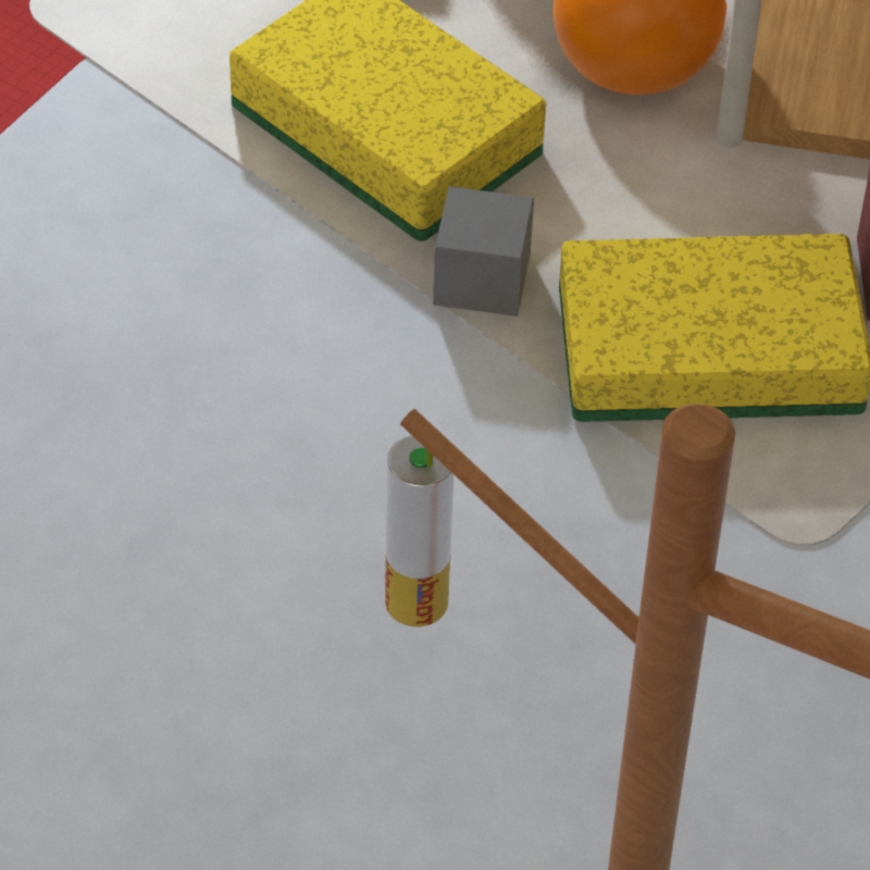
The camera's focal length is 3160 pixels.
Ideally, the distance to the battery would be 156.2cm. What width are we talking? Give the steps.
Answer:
Distance ≈ 87.2 cm
Edge pixels: (386, 530), (450, 532)
Size in the image = √((450 - 386)² + (532 - 530)²) = 64 px
Actual size = distance × size in the image / focal length = 87.2 × 64 / 3160 = 1.8 cm
